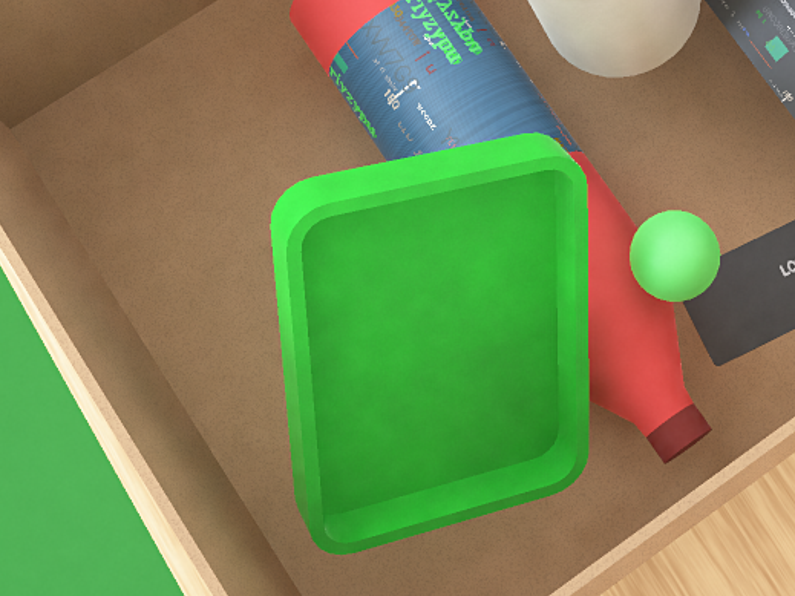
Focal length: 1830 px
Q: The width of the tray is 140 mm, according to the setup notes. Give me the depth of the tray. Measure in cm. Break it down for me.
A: True span = 14.0 cm (given)
Edge pixels: (282, 357), (587, 330)
Span in pixels = √((587 − 282)² + (357 − 330)²) = 306 px
Distance from the camera = focal length × true span / span in pixels = 1830 × 14.0 / 306 = 83.7 cm
